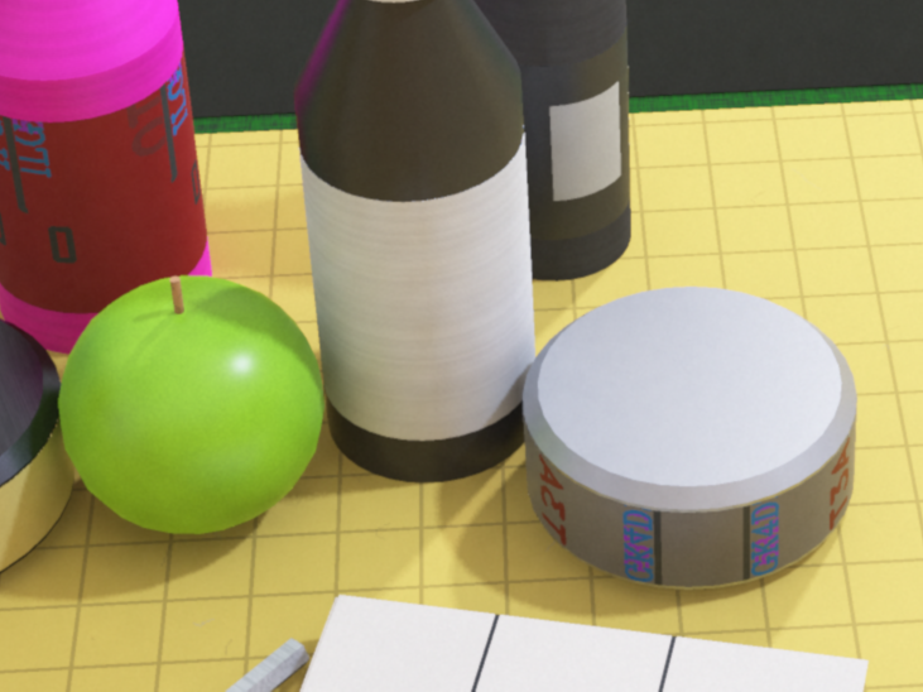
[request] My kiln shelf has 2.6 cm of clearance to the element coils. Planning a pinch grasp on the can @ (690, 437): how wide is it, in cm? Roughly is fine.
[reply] 8 cm.
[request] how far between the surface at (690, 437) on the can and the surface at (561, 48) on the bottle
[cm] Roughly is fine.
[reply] 12 cm.
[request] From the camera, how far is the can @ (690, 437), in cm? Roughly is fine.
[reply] 75 cm.
